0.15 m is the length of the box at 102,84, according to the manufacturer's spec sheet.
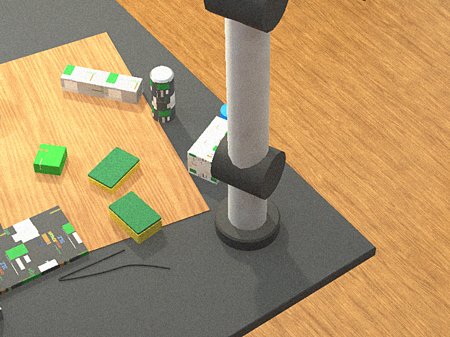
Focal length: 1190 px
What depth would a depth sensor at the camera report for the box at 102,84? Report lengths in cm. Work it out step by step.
True span = 15.0 cm (as stated)
Edge pixels: (61, 76), (142, 92)
Span in pixels = √((142 − 61)² + (92 − 76)²) = 83 px
Distance = focal length × true span / span in pixels = 1190 × 15.0 / 83 = 215.1 cm
